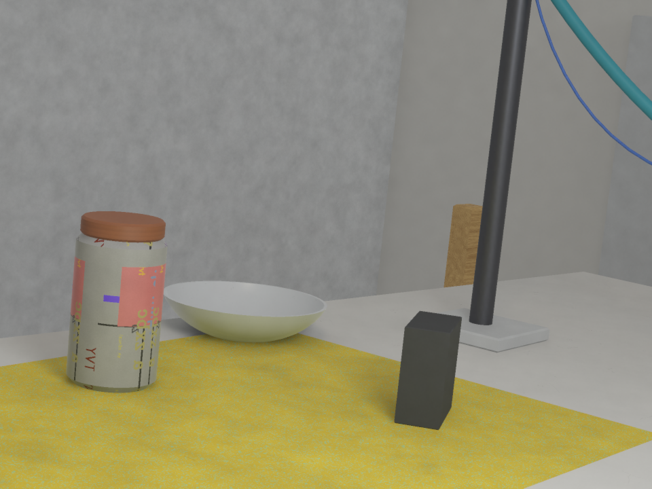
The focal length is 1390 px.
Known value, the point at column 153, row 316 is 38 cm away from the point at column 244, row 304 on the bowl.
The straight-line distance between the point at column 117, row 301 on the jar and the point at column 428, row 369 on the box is 30 cm.
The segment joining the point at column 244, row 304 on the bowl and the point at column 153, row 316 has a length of 38 cm.
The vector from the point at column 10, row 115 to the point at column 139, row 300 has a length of 310.6 cm.
